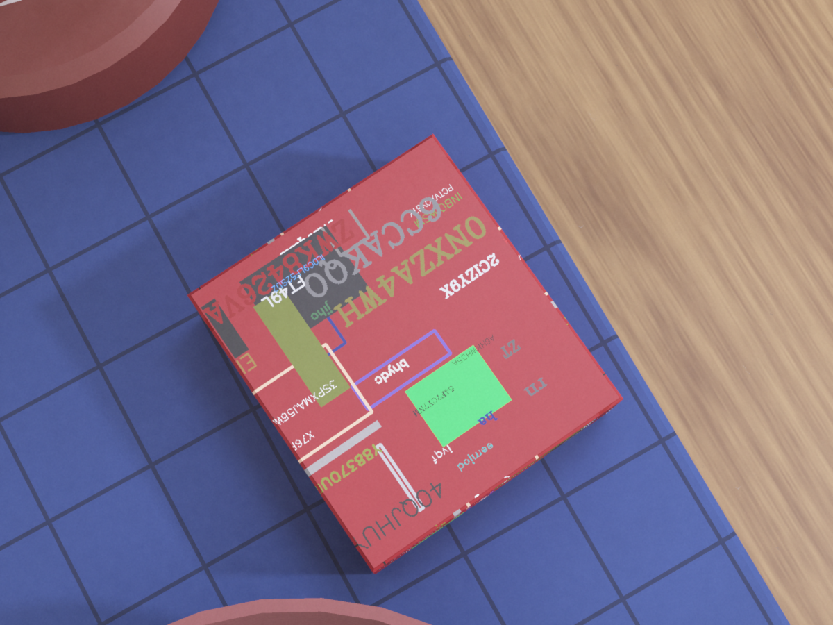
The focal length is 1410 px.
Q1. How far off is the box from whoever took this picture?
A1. 34.1 centimeters

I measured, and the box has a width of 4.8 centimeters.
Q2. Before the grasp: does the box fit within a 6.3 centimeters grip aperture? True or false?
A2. true

